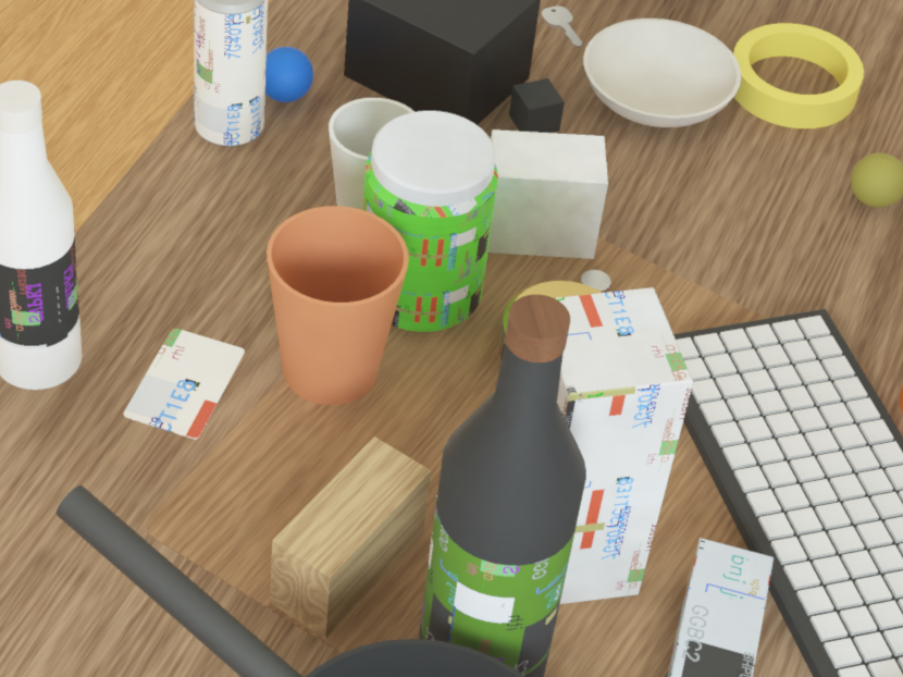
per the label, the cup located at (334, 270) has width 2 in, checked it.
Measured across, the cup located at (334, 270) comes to 2 in.
